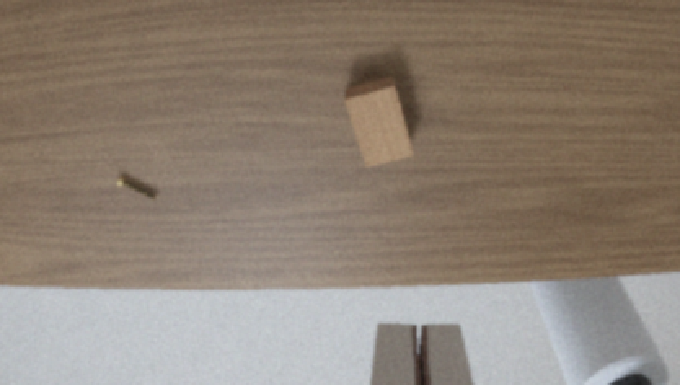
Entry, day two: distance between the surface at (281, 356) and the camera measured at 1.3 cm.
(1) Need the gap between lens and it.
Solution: About 1.282 meters, going by the photo. Is 1.3 cm a typo?
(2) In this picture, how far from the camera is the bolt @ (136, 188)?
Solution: 0.359 meters
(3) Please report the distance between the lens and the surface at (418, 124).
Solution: 0.337 meters
